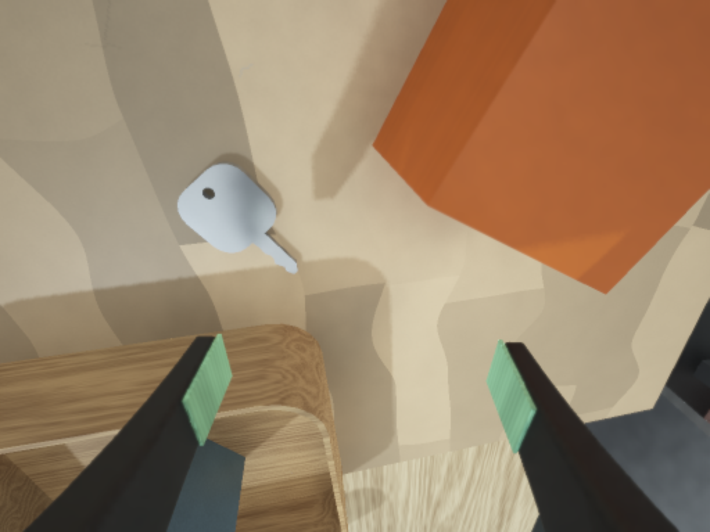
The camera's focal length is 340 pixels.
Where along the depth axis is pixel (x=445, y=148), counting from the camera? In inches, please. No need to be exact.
3in
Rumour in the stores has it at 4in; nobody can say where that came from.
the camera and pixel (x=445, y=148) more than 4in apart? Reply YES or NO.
NO
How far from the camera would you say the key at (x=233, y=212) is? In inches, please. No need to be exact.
5in
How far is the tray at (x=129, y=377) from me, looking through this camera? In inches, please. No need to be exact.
5in
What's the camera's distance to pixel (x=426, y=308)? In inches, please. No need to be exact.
6in
